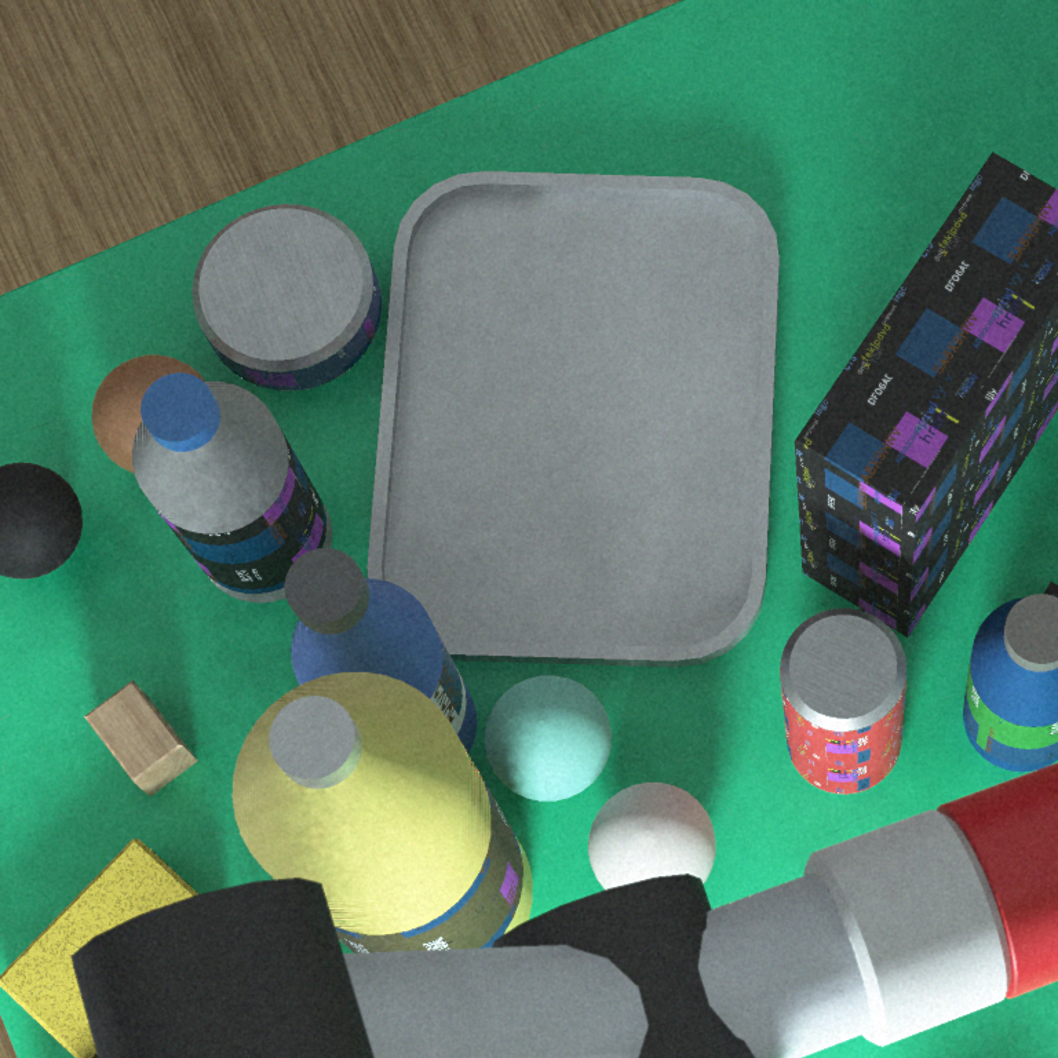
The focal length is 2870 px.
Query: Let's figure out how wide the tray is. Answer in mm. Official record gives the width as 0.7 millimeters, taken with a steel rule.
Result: That 0.7 millimeters doesn't fit this picture. I'd estimate 185 millimeters.
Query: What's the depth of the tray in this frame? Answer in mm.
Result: about 1365 millimeters
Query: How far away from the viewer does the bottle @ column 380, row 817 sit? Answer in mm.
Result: about 1042 millimeters
